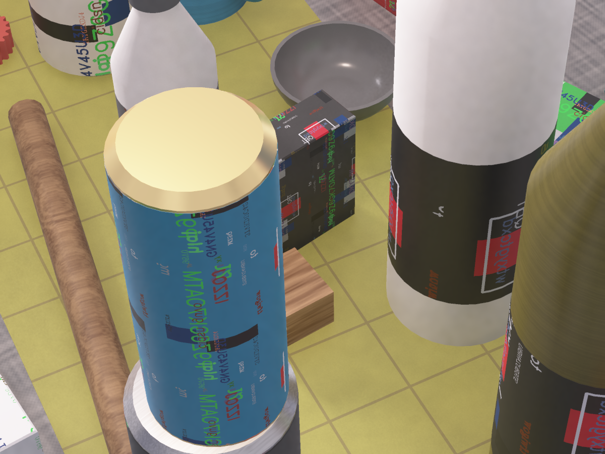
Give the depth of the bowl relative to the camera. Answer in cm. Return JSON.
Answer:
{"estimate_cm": 100.1}
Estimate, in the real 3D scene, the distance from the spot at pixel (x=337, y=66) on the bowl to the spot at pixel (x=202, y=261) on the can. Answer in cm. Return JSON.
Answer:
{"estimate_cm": 58.7}
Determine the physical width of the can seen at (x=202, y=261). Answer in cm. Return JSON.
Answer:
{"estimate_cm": 5.2}
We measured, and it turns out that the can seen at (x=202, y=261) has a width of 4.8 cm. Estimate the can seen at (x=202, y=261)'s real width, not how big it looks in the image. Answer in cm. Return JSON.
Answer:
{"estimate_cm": 4.8}
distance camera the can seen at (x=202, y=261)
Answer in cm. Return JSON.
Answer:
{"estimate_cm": 39.9}
